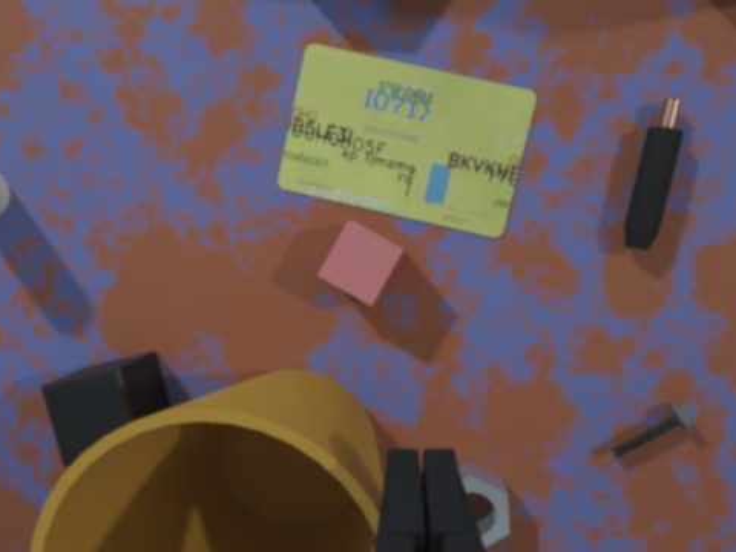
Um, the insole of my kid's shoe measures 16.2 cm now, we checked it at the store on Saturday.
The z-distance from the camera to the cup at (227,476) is 23.1 cm.
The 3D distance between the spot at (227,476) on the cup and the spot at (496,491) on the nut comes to 10.2 cm.
